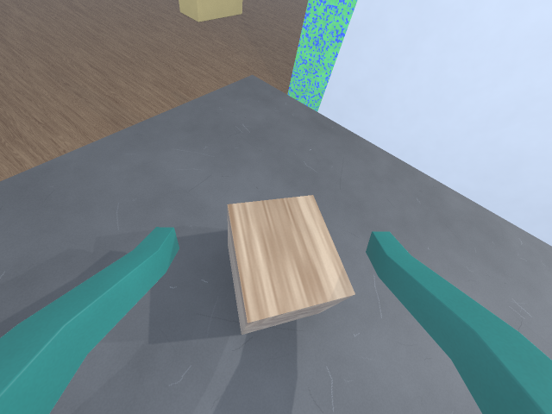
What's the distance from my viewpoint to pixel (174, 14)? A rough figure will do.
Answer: 187 centimeters
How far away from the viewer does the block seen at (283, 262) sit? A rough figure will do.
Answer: 10 centimeters
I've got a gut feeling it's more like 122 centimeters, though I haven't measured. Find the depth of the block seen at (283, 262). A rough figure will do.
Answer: 10 centimeters
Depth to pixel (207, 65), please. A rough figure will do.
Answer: 148 centimeters
